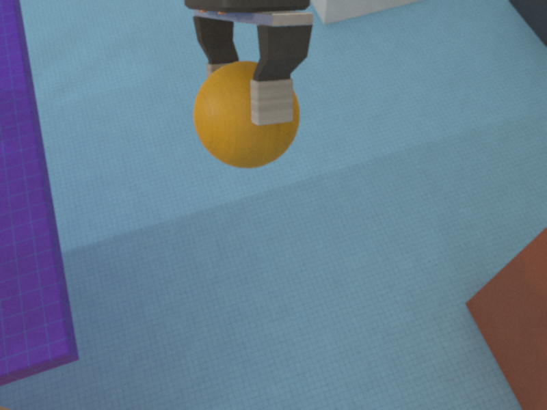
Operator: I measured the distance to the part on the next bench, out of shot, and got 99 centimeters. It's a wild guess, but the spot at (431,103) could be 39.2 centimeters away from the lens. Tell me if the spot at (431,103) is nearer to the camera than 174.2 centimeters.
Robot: yes
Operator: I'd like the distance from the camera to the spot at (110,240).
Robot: 124.5 centimeters
